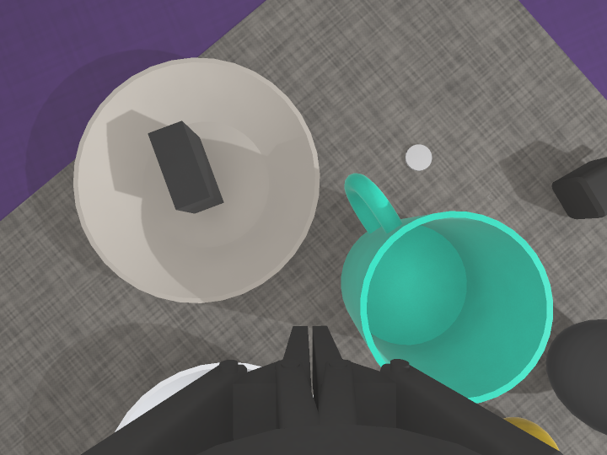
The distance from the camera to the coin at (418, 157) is 9.2 in.
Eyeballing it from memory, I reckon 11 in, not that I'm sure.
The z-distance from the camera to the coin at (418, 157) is 9.2 in.
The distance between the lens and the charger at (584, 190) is 8.2 in.
